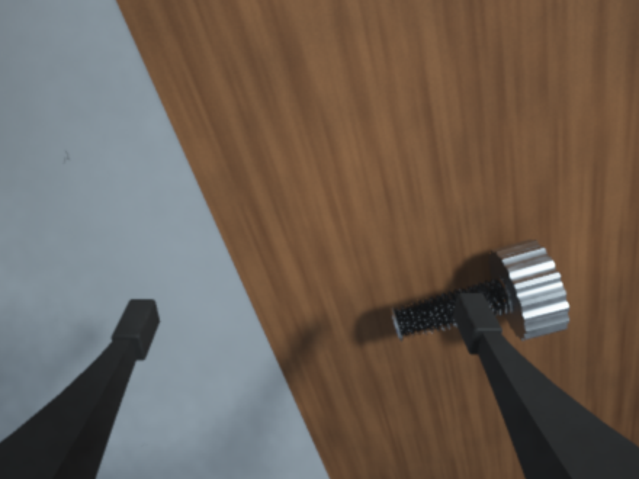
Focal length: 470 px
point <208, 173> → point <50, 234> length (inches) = 2.9
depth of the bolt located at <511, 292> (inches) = 7.2
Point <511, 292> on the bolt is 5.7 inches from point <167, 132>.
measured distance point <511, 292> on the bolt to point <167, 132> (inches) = 5.7
